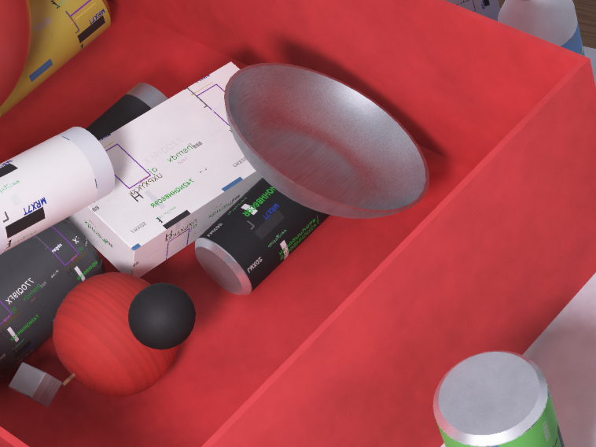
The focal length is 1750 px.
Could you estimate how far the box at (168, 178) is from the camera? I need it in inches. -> It's roughly 48.4 inches from the lens.
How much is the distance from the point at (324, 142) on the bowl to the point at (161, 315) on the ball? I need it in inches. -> Around 7.8 inches.
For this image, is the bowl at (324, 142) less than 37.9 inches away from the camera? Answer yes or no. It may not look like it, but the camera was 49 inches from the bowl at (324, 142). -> no
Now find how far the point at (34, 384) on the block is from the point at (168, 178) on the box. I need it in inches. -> Straight line: 7 inches.
